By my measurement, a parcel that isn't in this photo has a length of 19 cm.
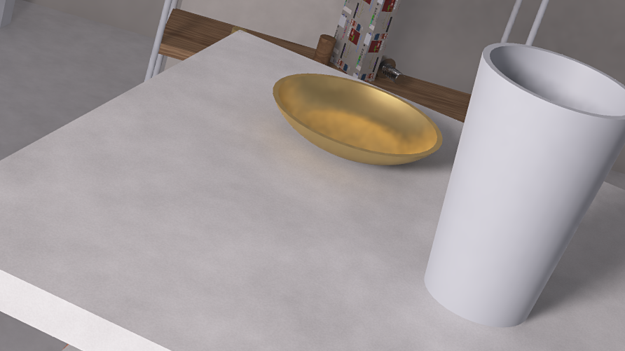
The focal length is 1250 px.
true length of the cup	11.8 cm
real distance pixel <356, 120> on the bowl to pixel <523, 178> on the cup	19.6 cm
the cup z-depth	49 cm
